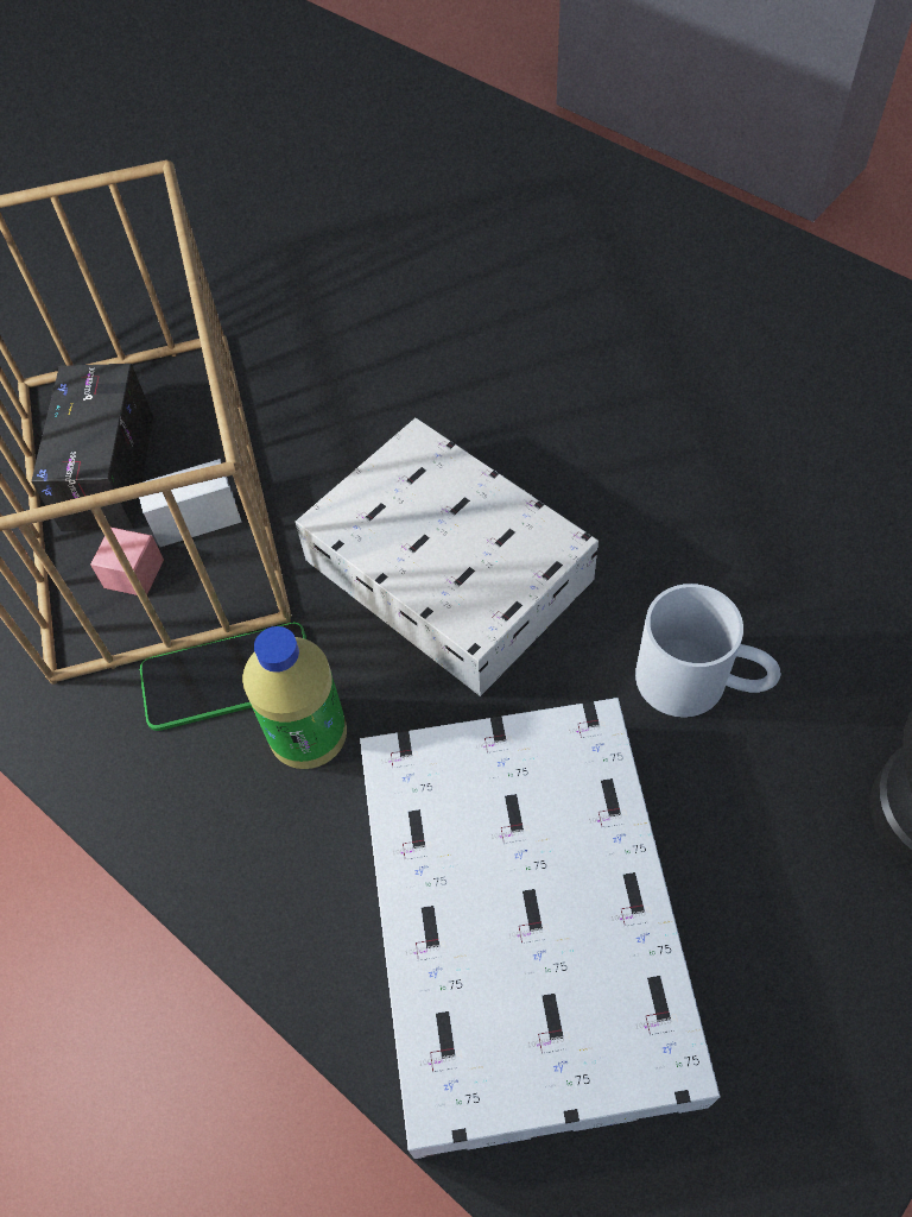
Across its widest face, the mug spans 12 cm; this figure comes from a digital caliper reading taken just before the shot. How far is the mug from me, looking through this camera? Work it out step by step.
Actual size = 12.0 cm (your figure)
Edges: (636, 668), (742, 630)
Apparent size = sqrt((742 - 636)**2 + (668 - 630)**2) = 113 px
Focal length ~ 1110 px
Distance = focal length * actual size / apparent size = 1110 * 12.0 / 113 = 117.9 cm
